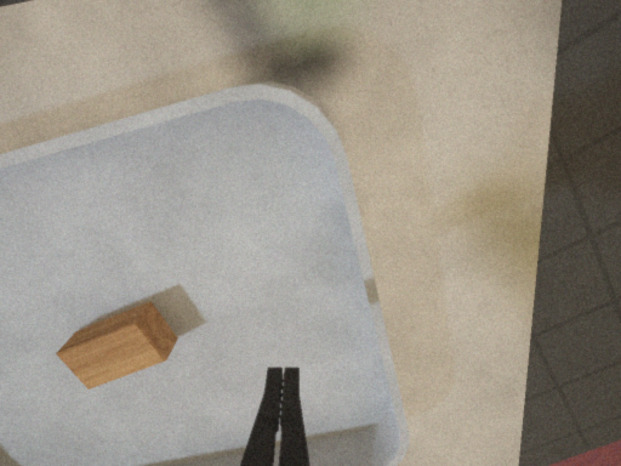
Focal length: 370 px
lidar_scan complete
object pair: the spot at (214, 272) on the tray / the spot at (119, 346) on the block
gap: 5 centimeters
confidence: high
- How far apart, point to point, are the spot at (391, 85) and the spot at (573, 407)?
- about 19.1 centimeters
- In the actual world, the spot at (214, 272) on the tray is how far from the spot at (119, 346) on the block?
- 5 centimeters
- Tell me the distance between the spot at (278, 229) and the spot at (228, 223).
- about 2 centimeters
